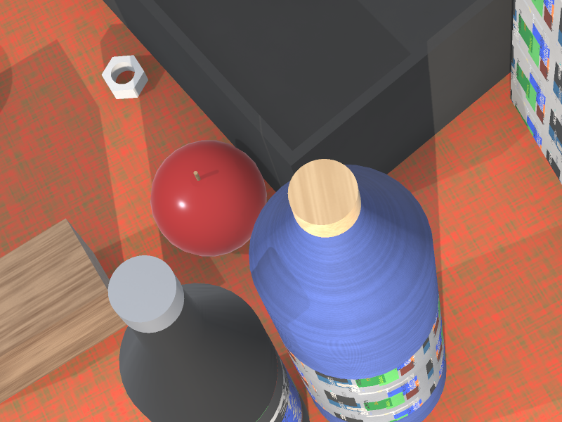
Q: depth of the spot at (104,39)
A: 100.8 cm
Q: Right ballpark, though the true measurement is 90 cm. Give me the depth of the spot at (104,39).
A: 90 cm
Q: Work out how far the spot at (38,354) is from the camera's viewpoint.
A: 79.9 cm
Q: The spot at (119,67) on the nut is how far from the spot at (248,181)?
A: 13.7 cm
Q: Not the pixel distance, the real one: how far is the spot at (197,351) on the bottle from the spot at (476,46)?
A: 27.7 cm
